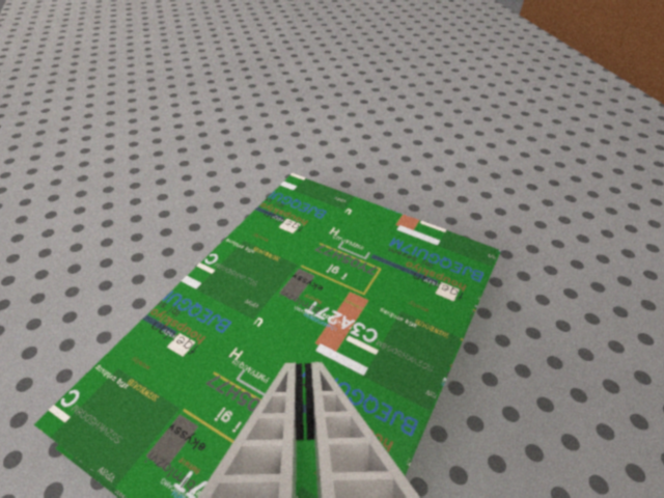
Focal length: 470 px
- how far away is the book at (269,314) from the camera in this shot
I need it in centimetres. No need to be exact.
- About 20 cm
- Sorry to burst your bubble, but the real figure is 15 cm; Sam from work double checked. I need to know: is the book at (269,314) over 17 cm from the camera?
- No
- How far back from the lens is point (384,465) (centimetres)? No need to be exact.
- About 6 cm
